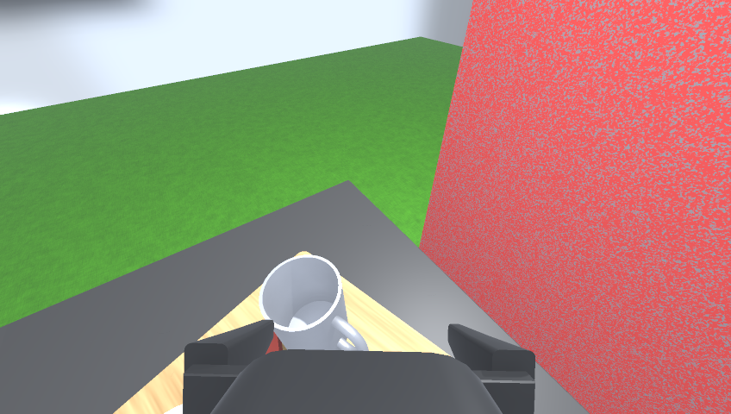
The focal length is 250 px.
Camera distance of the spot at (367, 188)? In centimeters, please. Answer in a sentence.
Along the camera's viewing axis, the spot at (367, 188) is 179.5 cm out.
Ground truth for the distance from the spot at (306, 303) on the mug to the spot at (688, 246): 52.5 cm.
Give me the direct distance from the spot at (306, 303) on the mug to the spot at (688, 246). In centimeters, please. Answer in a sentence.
The segment joining the spot at (306, 303) on the mug and the spot at (688, 246) has a length of 52.5 cm.
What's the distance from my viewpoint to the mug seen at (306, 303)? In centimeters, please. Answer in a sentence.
The mug seen at (306, 303) has a depth from the camera of 32 cm.
